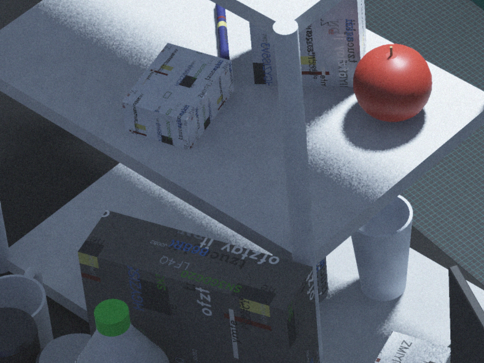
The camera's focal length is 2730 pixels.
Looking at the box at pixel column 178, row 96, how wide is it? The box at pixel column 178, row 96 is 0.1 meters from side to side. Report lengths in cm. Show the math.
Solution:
Physical size ≈ 10.0 cm (as stated)
So the width is 10.0 cm.
